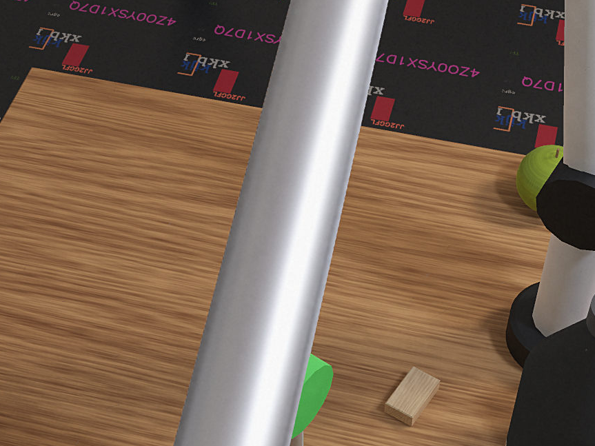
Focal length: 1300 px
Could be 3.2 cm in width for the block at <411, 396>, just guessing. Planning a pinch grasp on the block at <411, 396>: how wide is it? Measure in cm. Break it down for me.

Distance from the camera ≈ 106.6 cm
Edges: (398, 386), (425, 405)
Size in pixels = √((425 − 398)² + (405 − 386)²) = 33 px
True size = distance from the camera × size in pixels / focal length = 106.6 × 33 / 1300 = 2.7 cm
